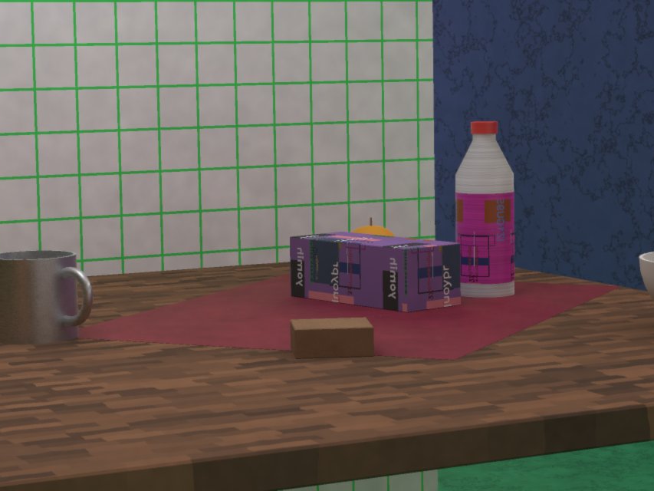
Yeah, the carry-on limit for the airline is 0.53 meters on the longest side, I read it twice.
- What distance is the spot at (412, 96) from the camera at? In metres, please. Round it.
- 2.5 meters
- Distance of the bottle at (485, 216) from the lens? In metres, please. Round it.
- 2.1 meters
